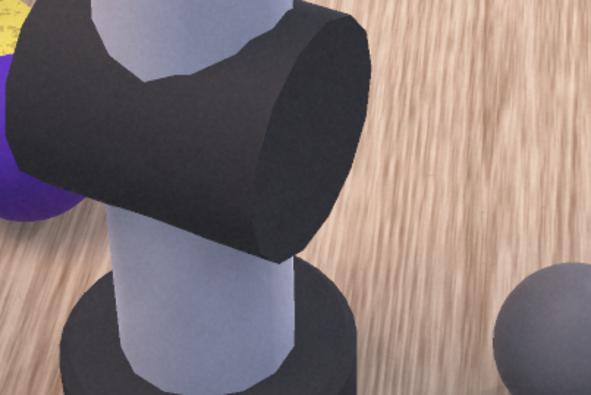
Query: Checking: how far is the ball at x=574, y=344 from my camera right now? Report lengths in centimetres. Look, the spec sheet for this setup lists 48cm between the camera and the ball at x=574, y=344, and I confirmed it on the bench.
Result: 48cm.
